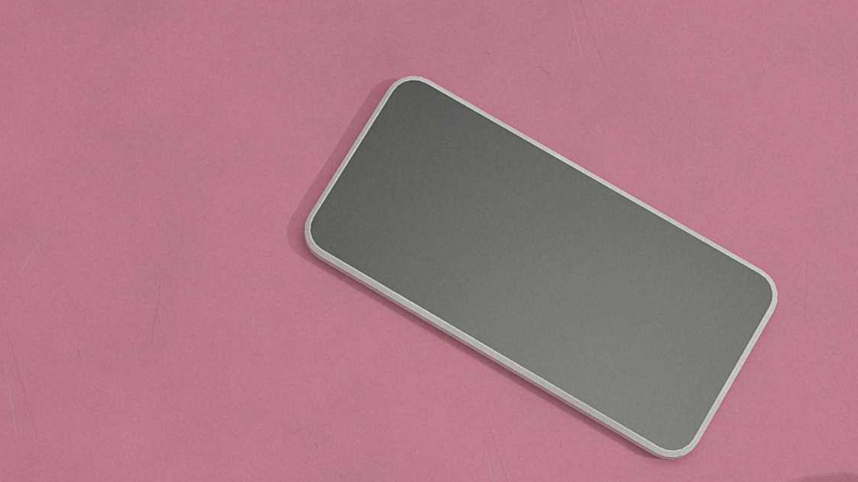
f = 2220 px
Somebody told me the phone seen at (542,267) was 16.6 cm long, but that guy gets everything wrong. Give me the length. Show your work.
Depth: about 76.5 cm
Edge pixels: (348, 153), (734, 378)
Span in pixels = sqrt((734 - 348)^2 + (378 - 153)^2) = 447 px
Physical span = depth * span in pixels / focal length = 76.5 * 447 / 2220 = 15.4 cm
